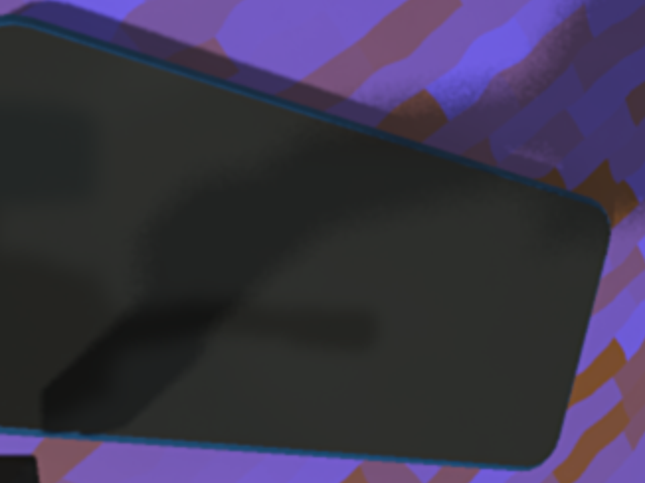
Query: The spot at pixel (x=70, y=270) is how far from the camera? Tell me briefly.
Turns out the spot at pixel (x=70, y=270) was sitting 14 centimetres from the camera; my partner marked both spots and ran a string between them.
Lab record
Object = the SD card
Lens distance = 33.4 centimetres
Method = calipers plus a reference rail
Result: From what you told me, 14 centimetres.
